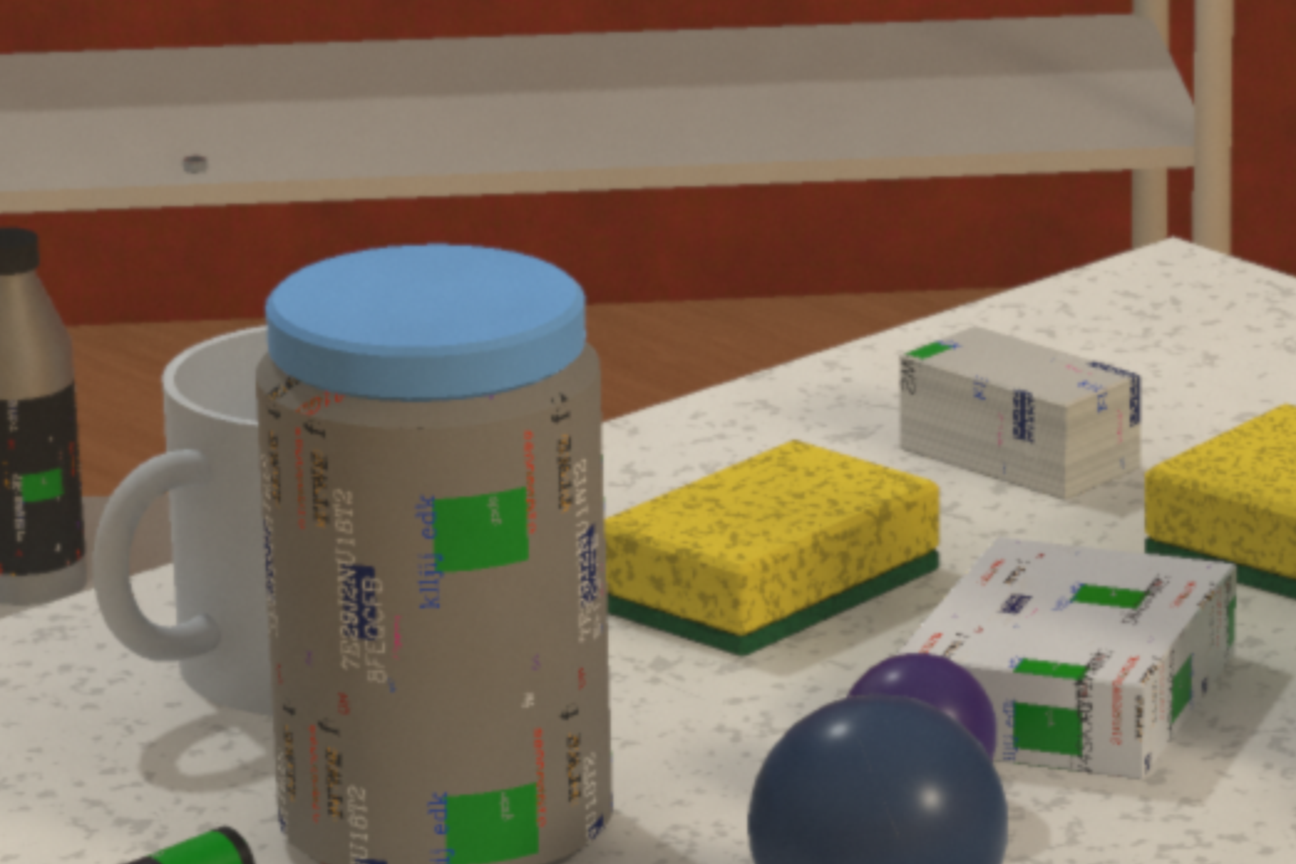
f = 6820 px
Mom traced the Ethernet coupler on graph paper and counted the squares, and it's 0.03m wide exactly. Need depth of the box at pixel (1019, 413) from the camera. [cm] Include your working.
True size ≈ 4.2 cm
Edges: (999, 478), (1038, 347)
Size in pixels = sqrt((1038 - 999)^2 + (478 - 347)^2) = 137 px
Depth = focal length * true size / size in pixels = 6820 * 4.2 / 137 = 209.1 cm
